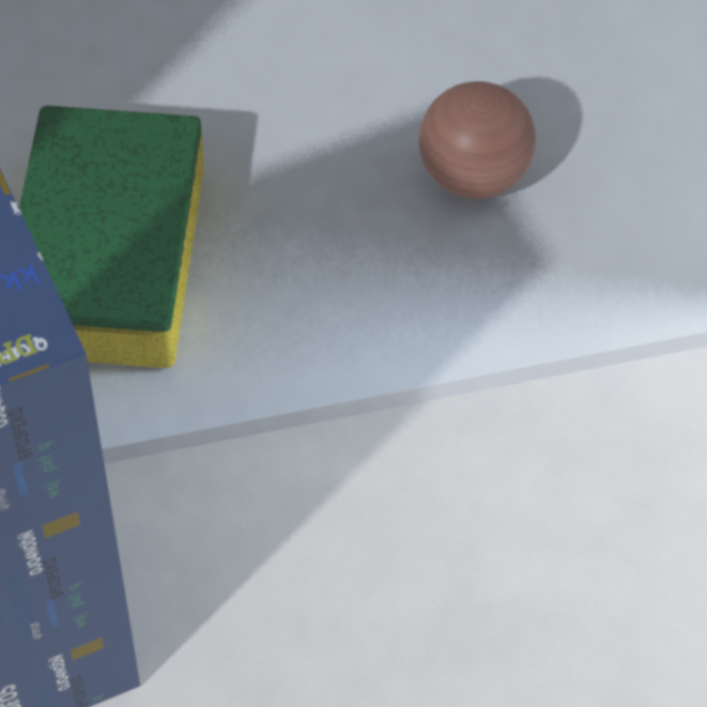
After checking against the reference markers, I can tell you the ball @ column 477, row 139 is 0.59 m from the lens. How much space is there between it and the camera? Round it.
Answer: The depth is 0.59 m.
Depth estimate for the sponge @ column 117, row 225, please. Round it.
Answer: It's 0.58 m away.
